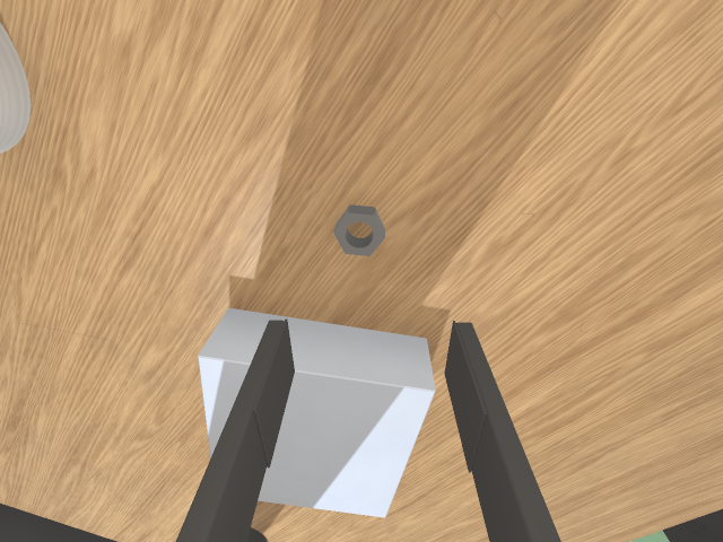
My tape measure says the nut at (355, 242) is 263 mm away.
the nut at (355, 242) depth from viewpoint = 263 mm
